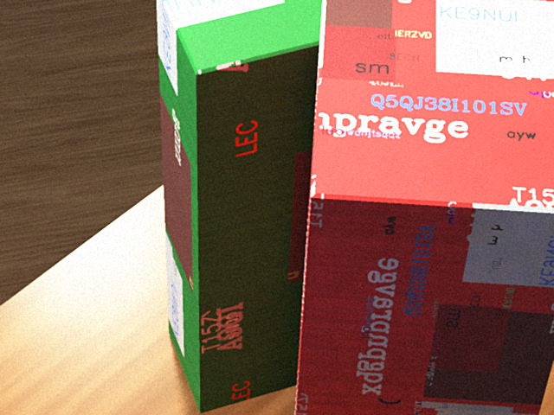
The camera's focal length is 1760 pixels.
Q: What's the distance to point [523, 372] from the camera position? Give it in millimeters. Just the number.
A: 469
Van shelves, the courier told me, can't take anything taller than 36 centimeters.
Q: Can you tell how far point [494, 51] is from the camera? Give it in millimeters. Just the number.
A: 446
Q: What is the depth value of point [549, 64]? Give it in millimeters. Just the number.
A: 444
